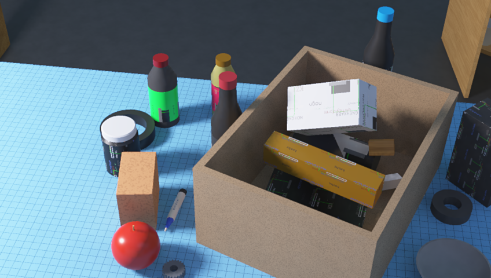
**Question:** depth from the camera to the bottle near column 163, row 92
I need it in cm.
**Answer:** 136.1

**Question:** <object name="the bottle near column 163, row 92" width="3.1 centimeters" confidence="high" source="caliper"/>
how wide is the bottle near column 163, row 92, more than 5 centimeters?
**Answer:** nope

